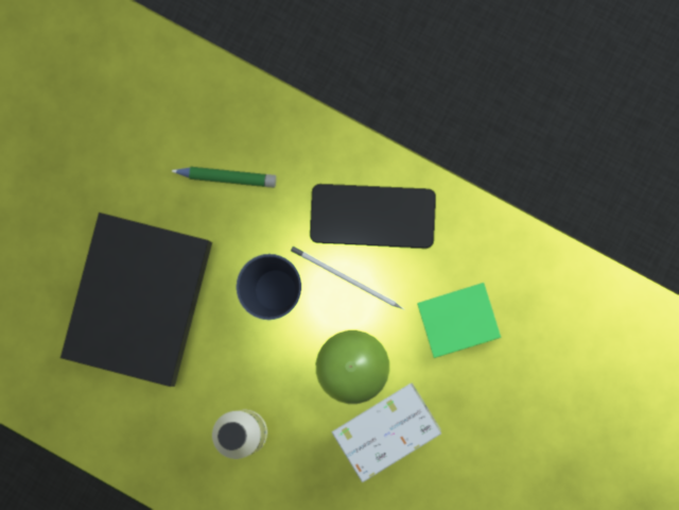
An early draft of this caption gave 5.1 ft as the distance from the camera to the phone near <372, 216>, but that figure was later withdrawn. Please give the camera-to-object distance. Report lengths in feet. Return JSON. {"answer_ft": 6.5}
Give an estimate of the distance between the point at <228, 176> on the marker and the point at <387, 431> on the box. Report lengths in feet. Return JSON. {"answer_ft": 1.2}
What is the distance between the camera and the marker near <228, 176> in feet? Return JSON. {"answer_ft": 6.5}
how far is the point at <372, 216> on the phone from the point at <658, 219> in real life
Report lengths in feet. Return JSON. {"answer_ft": 3.1}
